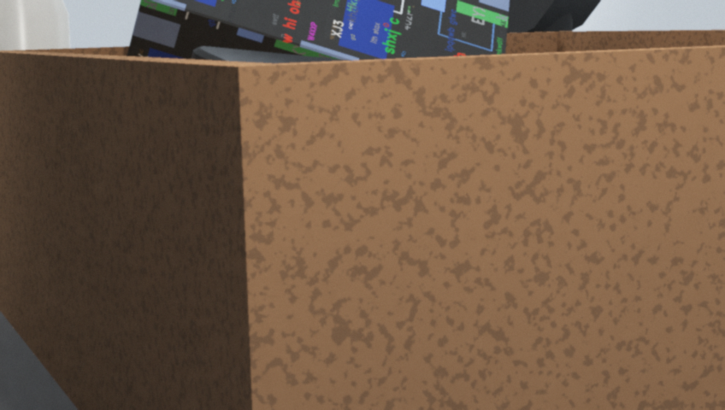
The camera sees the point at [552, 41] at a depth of 29.5 in.
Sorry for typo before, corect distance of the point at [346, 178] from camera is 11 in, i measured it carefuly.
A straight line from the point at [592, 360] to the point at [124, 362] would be 5.5 in long.
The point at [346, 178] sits 11 in from the camera.
